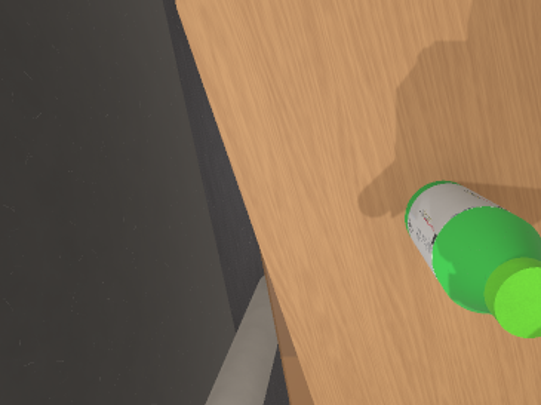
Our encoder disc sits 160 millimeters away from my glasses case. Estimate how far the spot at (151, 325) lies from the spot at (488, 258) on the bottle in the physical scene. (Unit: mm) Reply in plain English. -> The distance is about 720 millimeters.
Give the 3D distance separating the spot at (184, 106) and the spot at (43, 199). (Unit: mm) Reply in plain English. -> About 666 millimeters.
